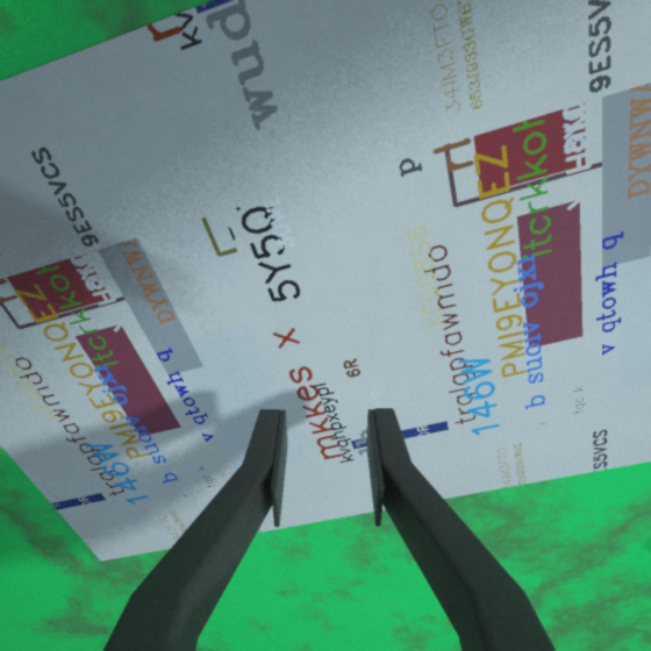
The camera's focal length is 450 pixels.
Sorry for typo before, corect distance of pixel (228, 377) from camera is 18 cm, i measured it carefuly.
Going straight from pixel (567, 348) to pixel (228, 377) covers 13.2 cm.
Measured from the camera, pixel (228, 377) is 18 cm away.
